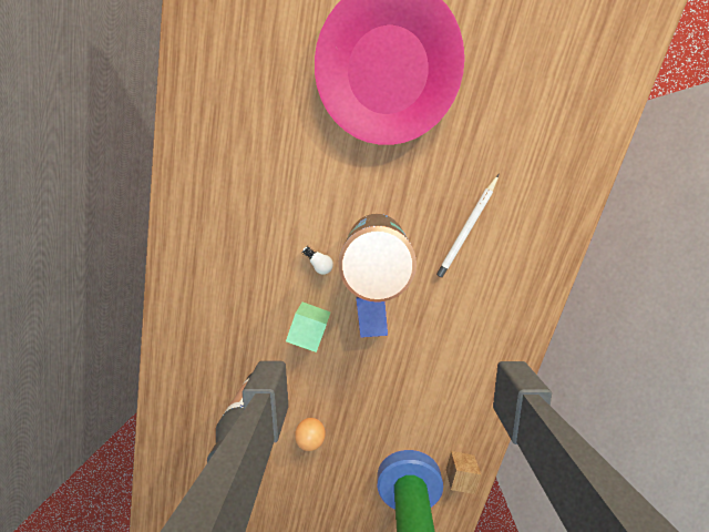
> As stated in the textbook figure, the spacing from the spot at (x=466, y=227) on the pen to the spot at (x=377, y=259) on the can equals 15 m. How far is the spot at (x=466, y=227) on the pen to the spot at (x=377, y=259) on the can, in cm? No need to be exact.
15 m can't be right. It looks like about 15 cm.
